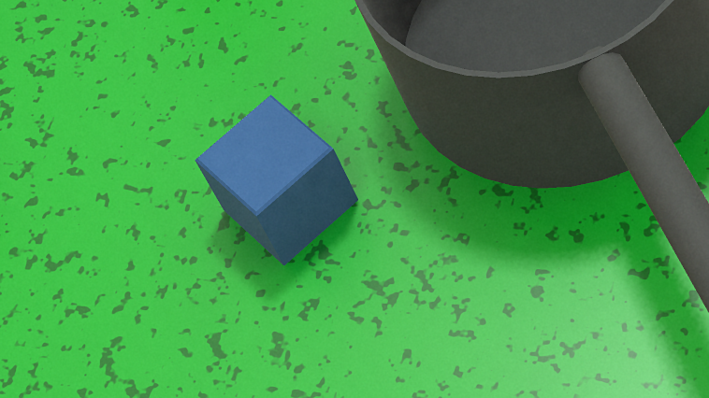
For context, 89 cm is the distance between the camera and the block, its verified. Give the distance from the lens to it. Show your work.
Distance ≈ 89.0 cm (your figure)
Answer: 89.0 cm
